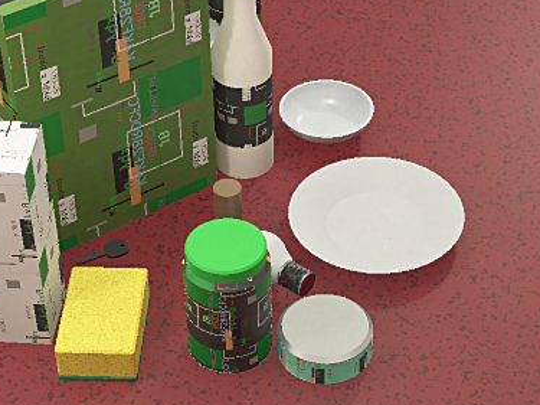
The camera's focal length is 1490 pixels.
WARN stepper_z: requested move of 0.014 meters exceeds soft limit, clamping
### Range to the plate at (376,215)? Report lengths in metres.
~1.47 meters

